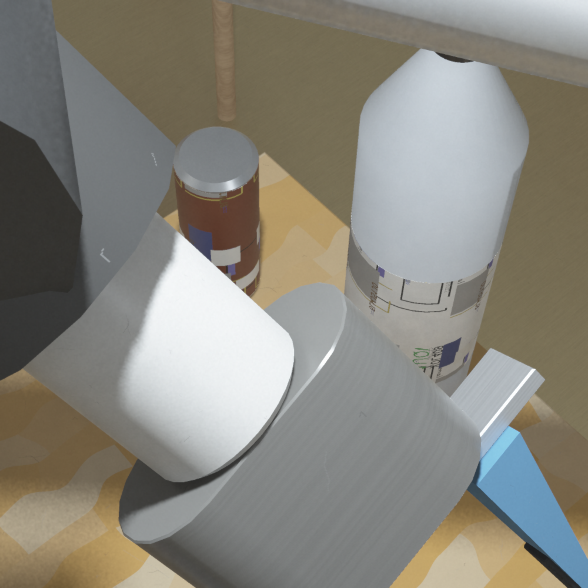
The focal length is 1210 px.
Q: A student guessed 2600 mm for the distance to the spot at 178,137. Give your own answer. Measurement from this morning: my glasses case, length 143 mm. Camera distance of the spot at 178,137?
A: 1788 mm
